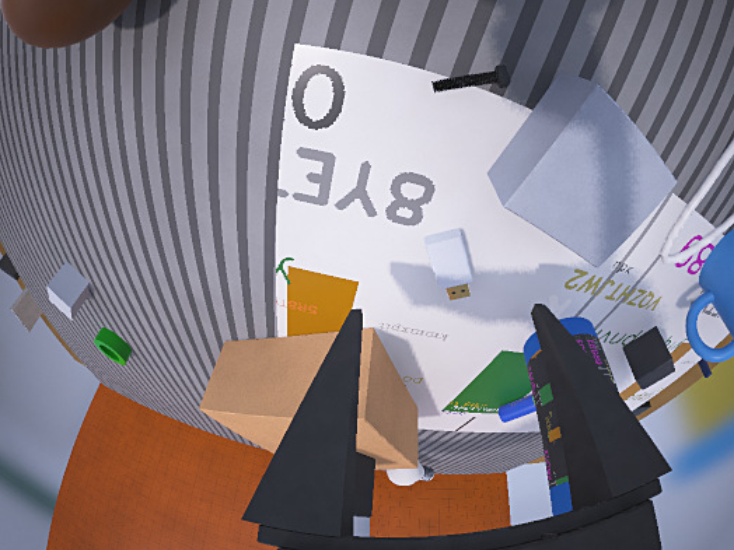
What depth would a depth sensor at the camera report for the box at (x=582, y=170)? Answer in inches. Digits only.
3.3
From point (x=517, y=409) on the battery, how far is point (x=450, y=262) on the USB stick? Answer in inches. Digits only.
8.2
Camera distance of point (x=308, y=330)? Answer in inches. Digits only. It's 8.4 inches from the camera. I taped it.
8.4
